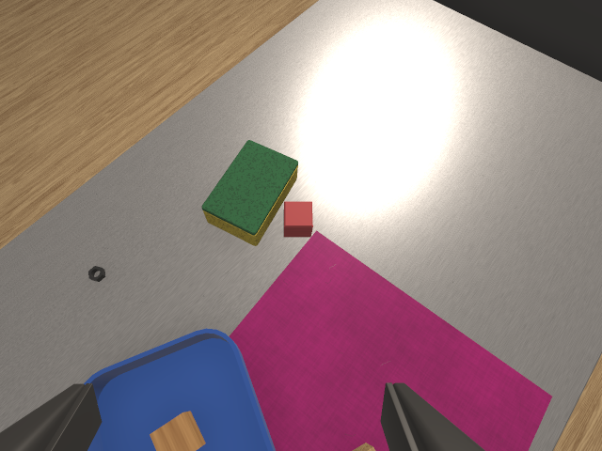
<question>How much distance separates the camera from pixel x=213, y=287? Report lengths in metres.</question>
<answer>0.421 m</answer>
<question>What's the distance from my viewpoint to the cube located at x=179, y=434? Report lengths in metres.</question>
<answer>0.324 m</answer>
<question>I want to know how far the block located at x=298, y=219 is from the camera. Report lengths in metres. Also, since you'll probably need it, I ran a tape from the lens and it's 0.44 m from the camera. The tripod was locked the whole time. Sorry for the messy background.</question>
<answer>0.44 m</answer>
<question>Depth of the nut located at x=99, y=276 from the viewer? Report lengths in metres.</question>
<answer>0.42 m</answer>
